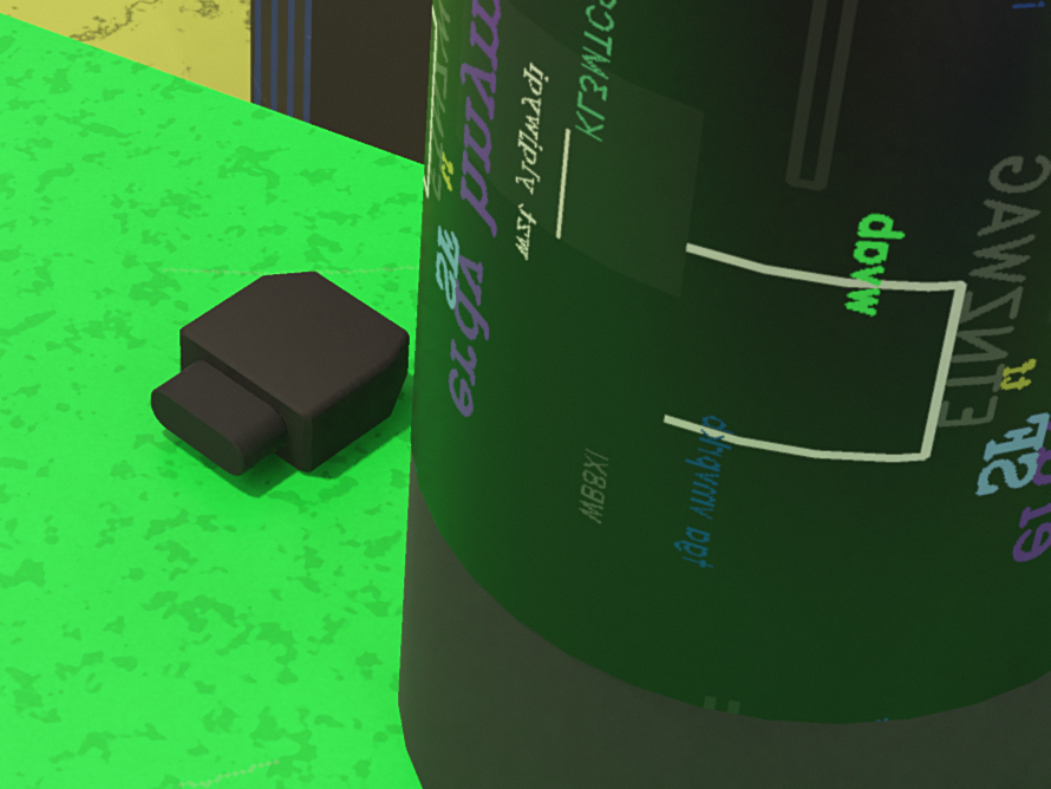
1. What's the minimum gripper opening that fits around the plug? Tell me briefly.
About 2.5 cm.
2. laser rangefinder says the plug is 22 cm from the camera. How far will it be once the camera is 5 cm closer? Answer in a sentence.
That comes to 17 cm.
